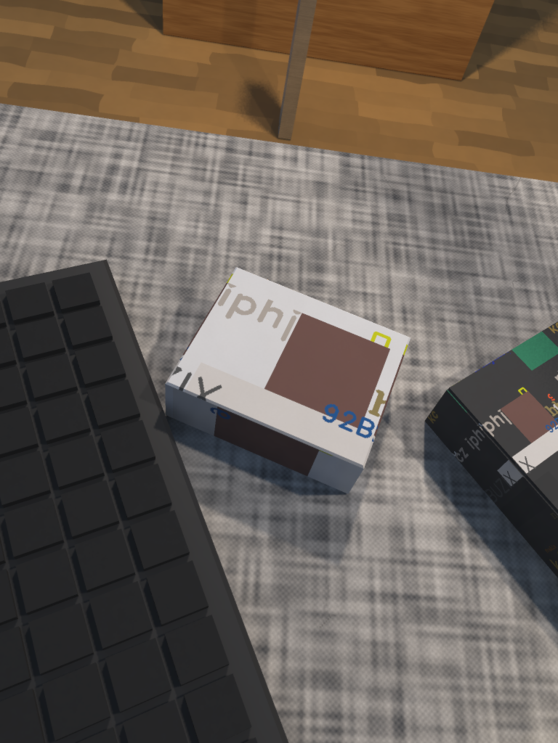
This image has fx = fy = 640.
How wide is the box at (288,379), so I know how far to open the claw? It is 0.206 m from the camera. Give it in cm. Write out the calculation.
Distance = 20.6 cm, as given
Endpoints: (194, 336), (381, 417)
Size in pixels = sqrt((381 - 194)^2 + (417 - 336)^2) = 204 px
Actual size = distance * size in pixels / focal length = 20.6 * 204 / 640 = 6.6 cm
